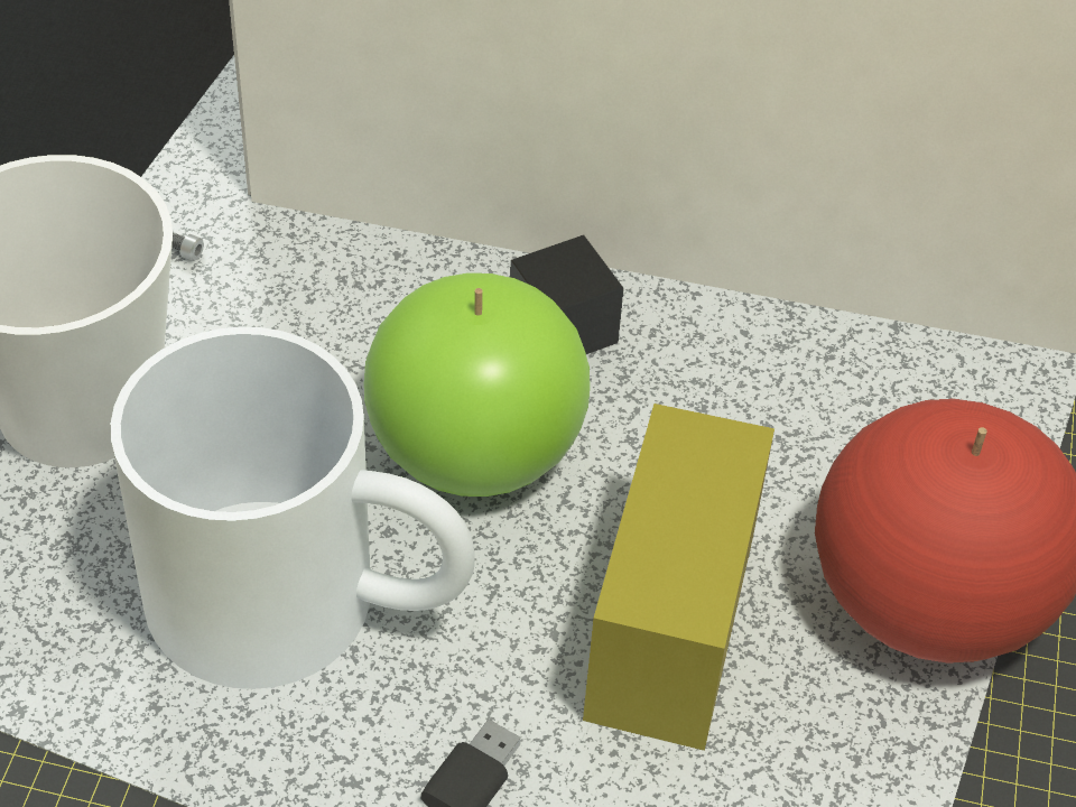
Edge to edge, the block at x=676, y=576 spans 39 millimeters.
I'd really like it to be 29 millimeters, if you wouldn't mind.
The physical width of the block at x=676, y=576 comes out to 39 millimeters.
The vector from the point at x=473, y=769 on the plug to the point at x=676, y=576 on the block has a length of 85 millimeters.
